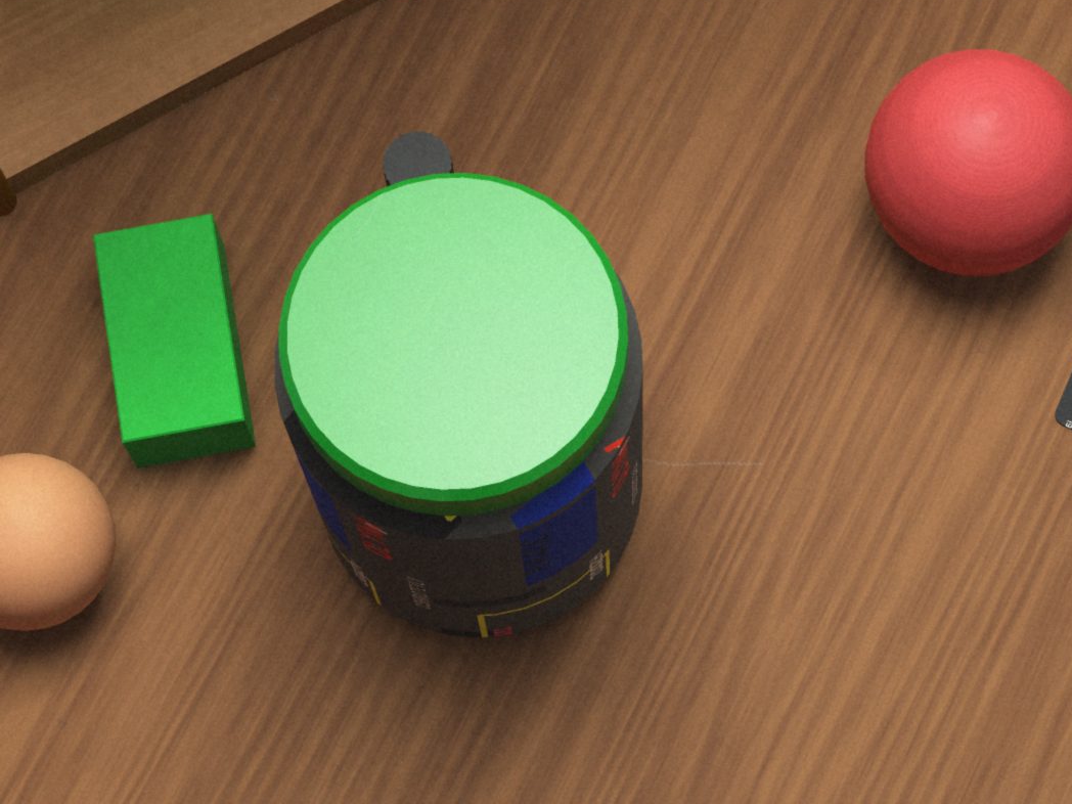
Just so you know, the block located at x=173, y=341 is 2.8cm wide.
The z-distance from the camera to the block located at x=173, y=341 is 59.7cm.
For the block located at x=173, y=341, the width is 2.8cm.
